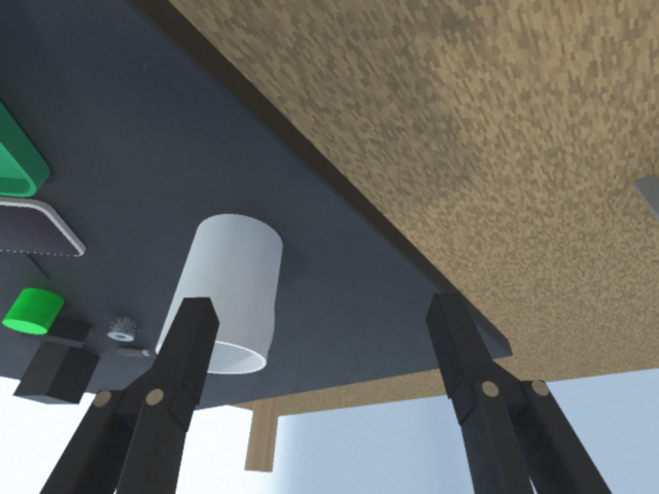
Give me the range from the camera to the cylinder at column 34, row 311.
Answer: 37.7 cm
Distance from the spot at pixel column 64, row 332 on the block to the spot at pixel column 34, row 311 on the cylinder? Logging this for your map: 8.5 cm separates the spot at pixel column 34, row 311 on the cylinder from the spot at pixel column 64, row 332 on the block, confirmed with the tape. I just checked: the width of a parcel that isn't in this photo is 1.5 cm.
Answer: 8.5 cm
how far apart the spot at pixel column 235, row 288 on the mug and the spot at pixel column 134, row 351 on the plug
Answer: 41.9 cm
